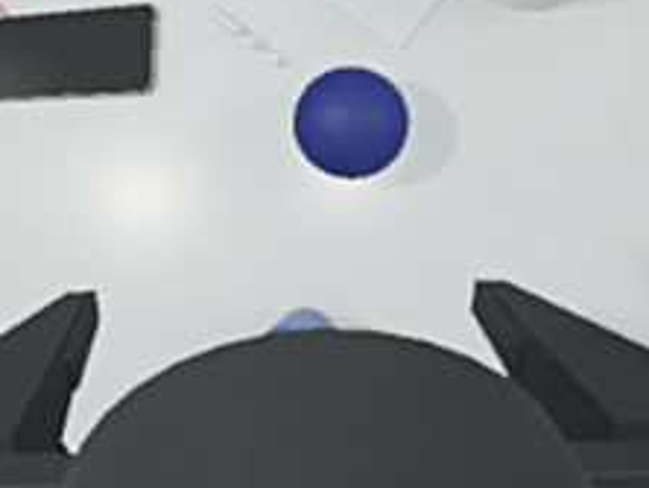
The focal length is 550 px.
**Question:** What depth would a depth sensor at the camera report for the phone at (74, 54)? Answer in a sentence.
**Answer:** The distance from the camera to the phone at (74, 54) is 38.3 cm.

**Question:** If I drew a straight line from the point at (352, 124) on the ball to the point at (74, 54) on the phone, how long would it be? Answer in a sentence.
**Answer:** The Euclidean distance from the point at (352, 124) on the ball to the point at (74, 54) on the phone measures 23.7 cm.

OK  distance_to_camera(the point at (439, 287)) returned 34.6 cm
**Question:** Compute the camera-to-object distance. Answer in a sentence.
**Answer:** Seen from the camera, the point at (439, 287) lies at a depth of 34.6 cm.

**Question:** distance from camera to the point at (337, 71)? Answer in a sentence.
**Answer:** The point at (337, 71) is at a depth of 29.3 cm.

